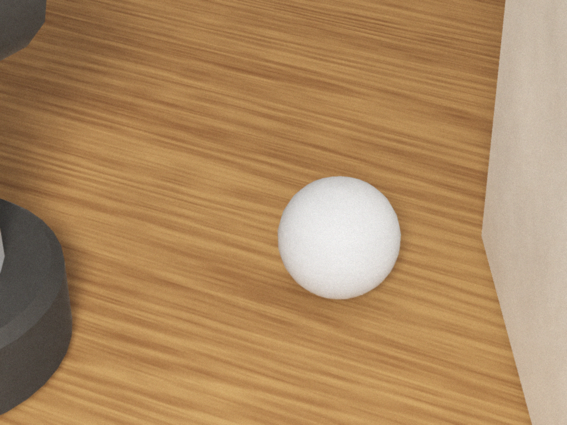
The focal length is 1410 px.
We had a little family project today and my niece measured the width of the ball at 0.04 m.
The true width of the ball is 0.04 m.
